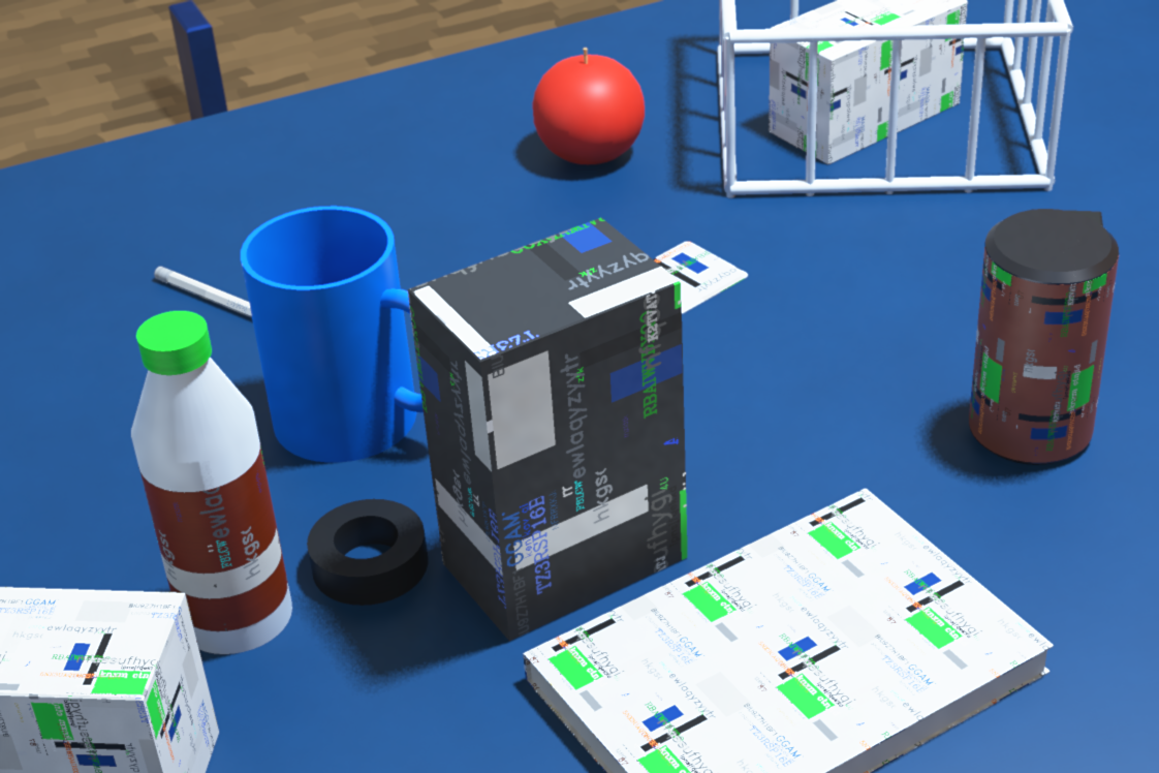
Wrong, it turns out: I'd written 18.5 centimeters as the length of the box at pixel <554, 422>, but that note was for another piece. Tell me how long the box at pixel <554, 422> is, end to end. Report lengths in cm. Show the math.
Depth ≈ 89.8 cm
Endpoints: (537, 241), (585, 605)
Size in pixels = √((585 − 537)² + (605 − 241)²) = 367 px
Focal length ≈ 1900 px
Real size = depth × size in pixels / focal length = 89.8 × 367 / 1900 = 17.3 cm
